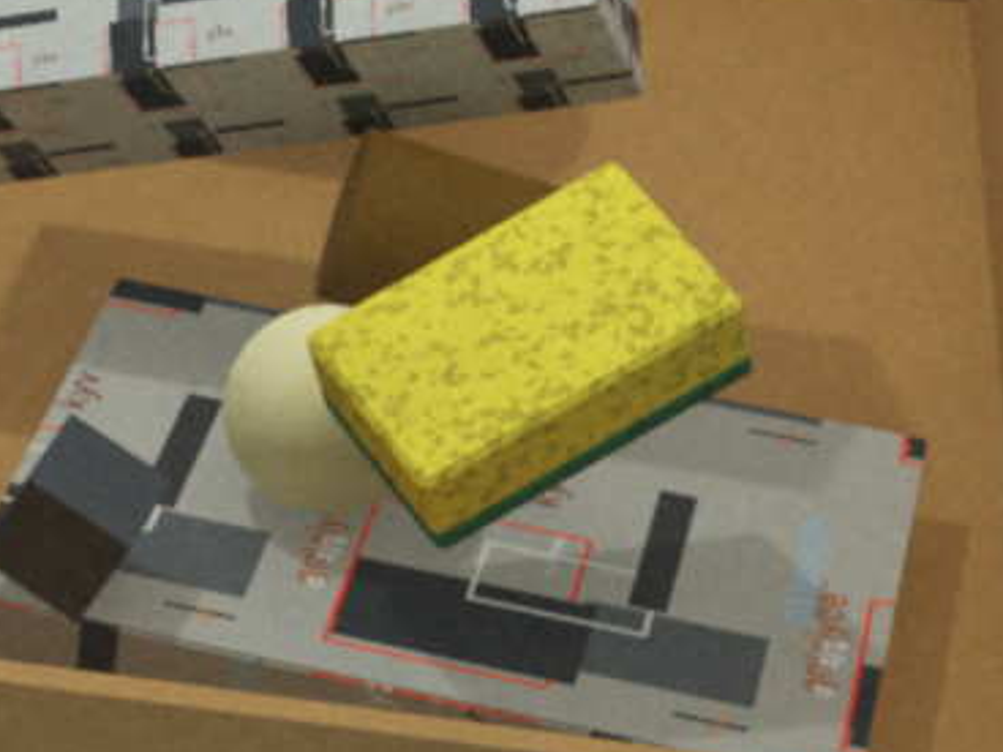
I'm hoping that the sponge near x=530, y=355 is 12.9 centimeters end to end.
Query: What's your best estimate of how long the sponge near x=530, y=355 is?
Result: 9.9 centimeters
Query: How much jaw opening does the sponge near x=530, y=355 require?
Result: 6.7 centimeters
